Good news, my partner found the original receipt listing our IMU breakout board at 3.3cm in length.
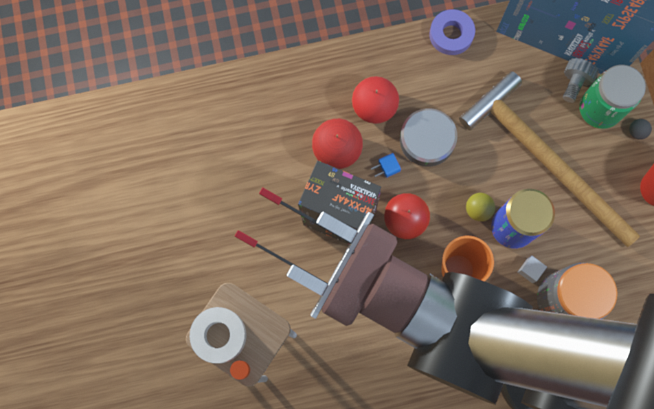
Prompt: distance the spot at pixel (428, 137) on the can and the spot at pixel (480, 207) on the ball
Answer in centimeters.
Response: 13.1cm.

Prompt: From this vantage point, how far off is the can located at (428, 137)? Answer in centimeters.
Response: 121.7cm.

